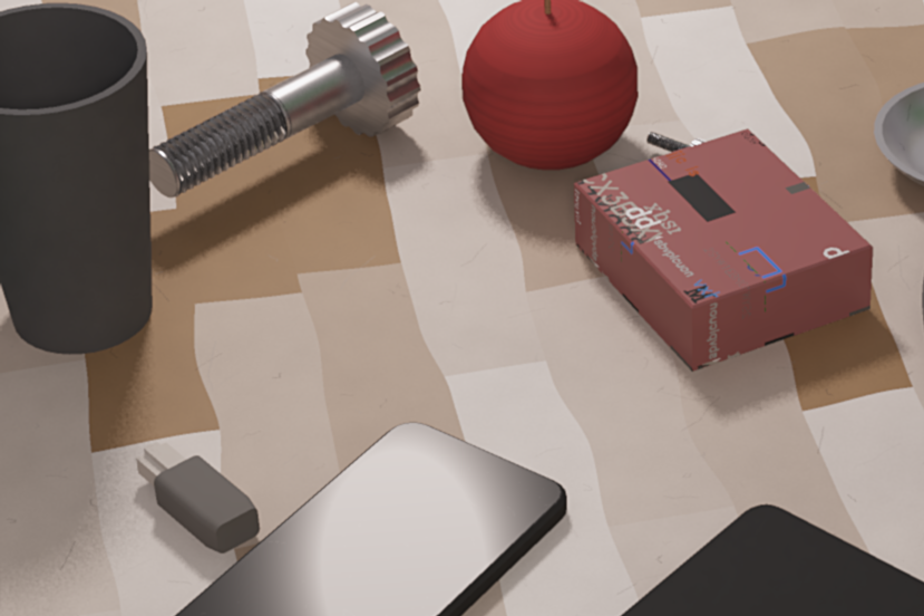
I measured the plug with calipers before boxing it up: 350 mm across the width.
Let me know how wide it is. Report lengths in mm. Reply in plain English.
That 350 mm doesn't fit this picture. I'd estimate 20 mm.
